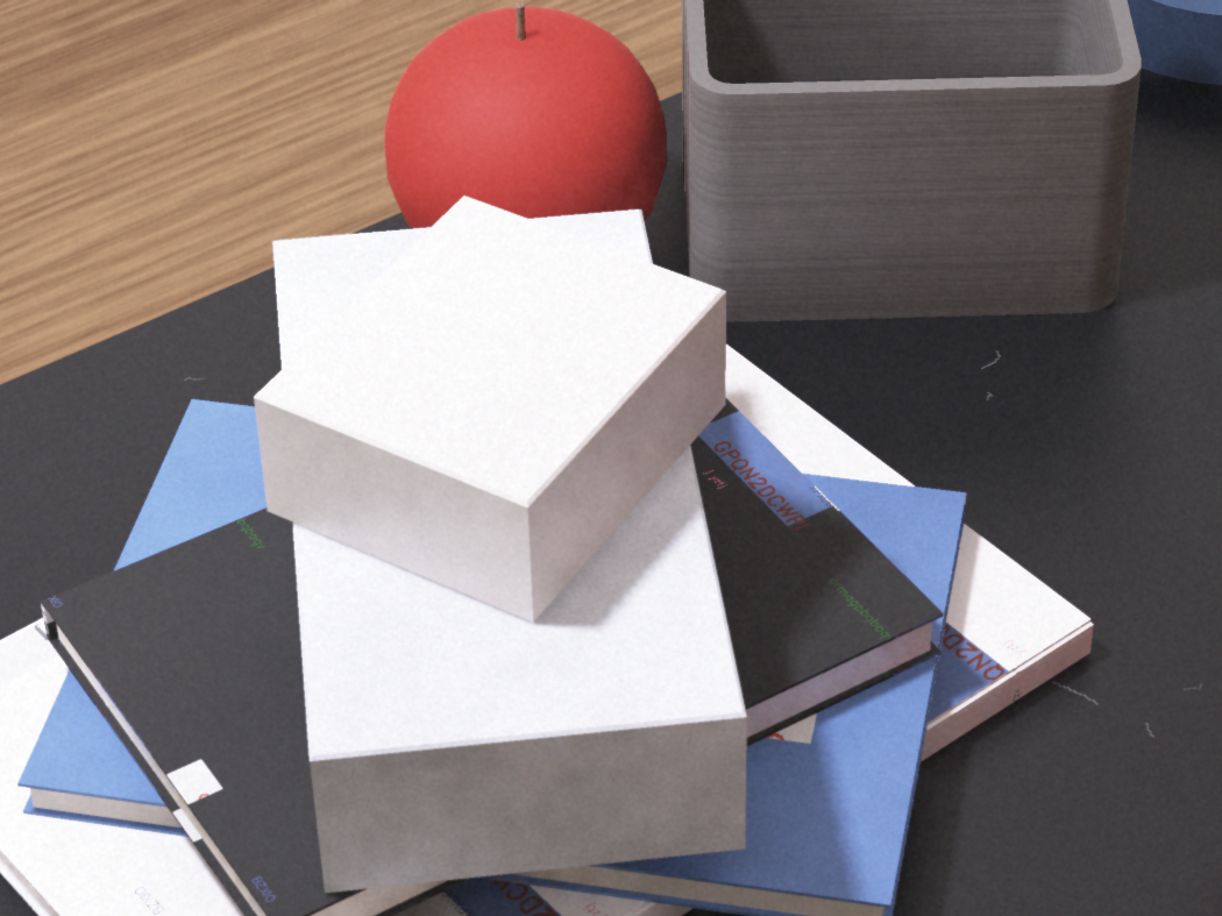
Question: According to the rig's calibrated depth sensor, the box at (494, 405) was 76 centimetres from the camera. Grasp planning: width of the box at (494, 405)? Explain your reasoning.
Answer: Distance ≈ 76.0 cm (your figure)
Edges: (325, 329), (664, 471)
Span in pixels = √((664 − 325)² + (471 − 329)²) = 368 px
Focal length ≈ 3330 px
Physical span = distance × span in pixels / focal length = 76.0 × 368 / 3330 = 8.4 cm
